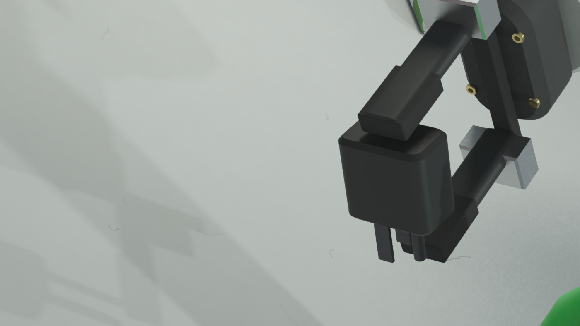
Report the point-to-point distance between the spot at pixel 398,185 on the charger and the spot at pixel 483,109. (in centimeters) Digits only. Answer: 33.4
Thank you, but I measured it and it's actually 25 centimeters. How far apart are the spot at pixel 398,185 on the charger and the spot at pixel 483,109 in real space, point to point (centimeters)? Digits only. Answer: 25
